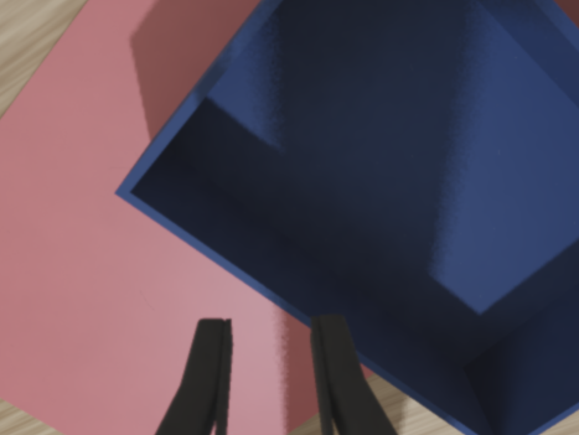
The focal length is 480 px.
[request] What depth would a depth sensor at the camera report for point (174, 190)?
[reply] 0.22 m
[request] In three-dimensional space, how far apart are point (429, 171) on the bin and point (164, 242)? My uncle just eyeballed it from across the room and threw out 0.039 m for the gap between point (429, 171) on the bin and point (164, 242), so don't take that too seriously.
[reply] 0.152 m
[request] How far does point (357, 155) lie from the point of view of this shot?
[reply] 0.252 m
